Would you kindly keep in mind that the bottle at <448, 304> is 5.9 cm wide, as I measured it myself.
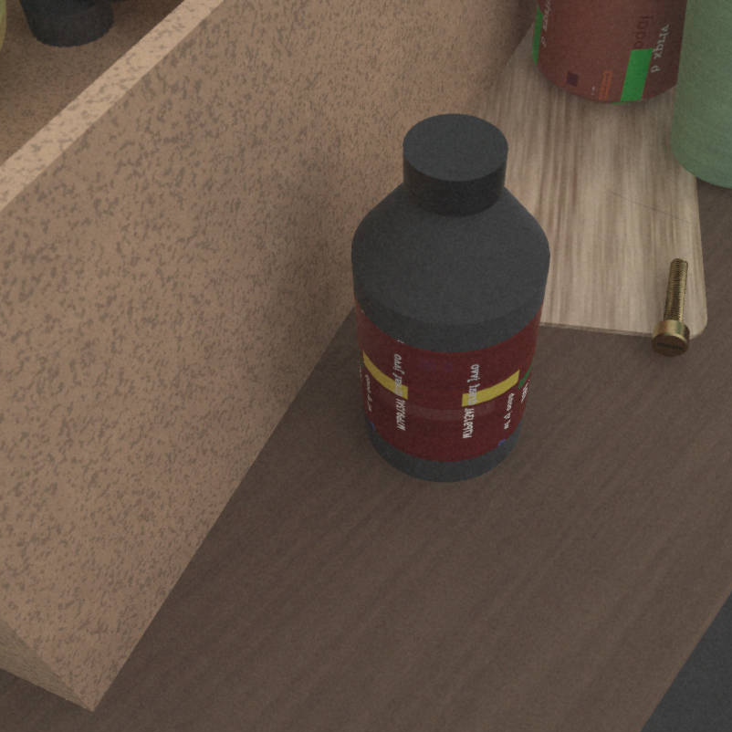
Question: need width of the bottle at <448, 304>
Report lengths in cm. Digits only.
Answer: 5.9

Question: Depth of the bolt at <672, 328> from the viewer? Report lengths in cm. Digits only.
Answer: 36

